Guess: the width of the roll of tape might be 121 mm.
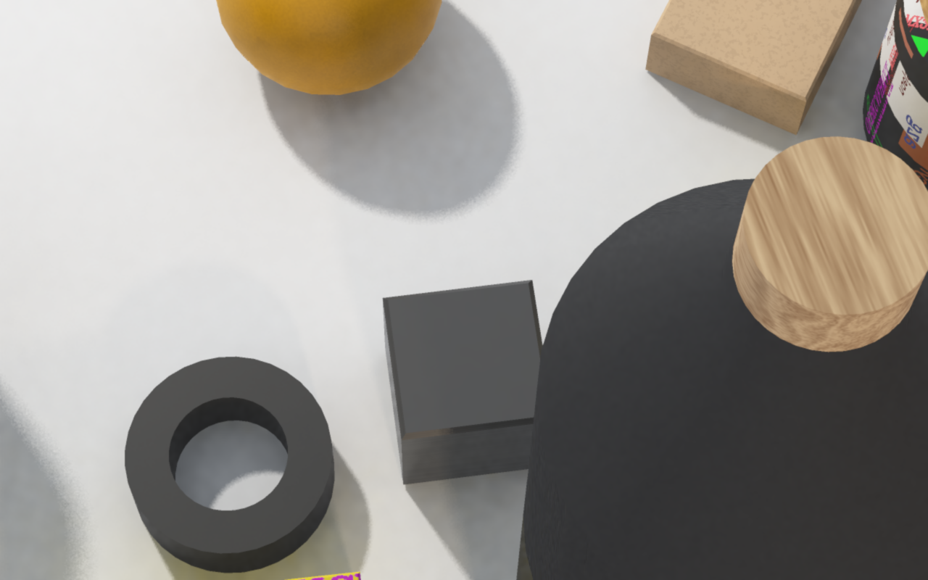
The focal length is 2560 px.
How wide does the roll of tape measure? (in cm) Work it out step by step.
Distance ≈ 68.5 cm
Edge pixels: (129, 485), (331, 444)
Apparent size = √((331 − 129)² + (485 − 444)²) = 206 px
True size = distance × apparent size / focal length = 68.5 × 206 / 2560 = 5.5 cm
